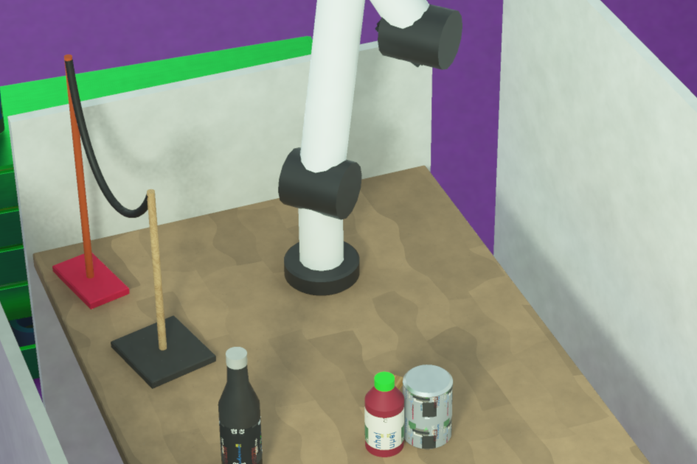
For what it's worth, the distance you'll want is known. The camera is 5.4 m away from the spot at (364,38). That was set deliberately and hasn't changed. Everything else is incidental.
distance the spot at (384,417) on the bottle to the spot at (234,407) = 0.2 m
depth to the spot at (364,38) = 5.4 m
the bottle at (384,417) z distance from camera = 2.8 m
